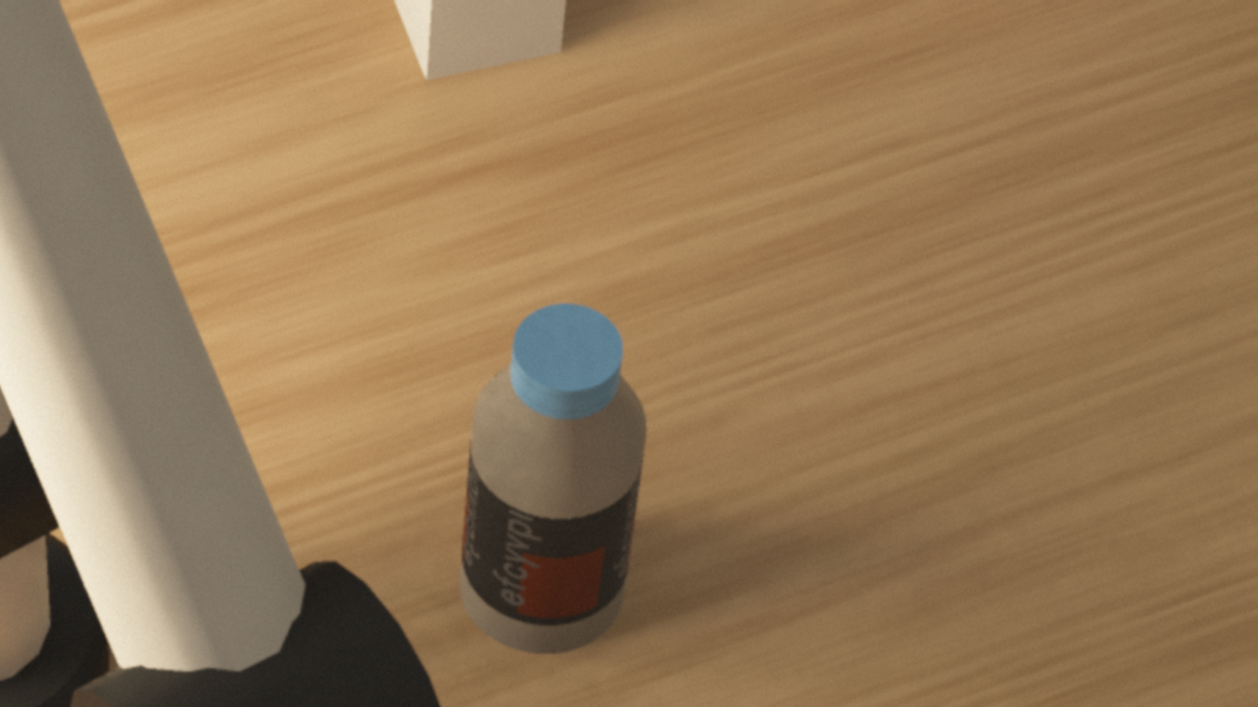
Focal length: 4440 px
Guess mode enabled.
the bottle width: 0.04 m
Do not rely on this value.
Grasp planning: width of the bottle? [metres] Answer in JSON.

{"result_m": 0.05}

